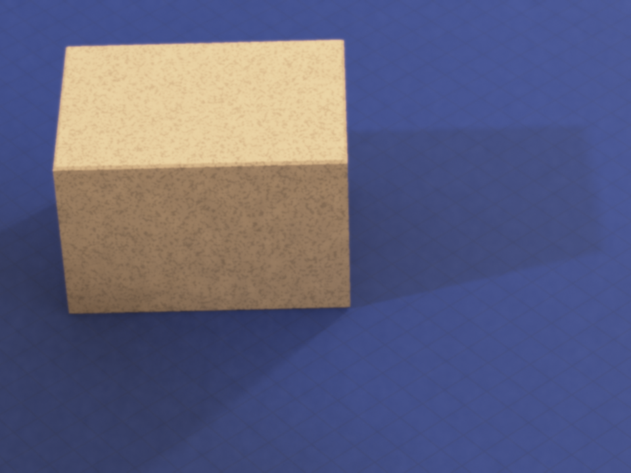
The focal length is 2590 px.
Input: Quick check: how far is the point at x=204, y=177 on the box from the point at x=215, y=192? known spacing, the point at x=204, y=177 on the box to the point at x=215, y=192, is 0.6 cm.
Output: According to the information above, 0.6 cm.
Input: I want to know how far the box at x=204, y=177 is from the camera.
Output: 68.8 cm from the camera.
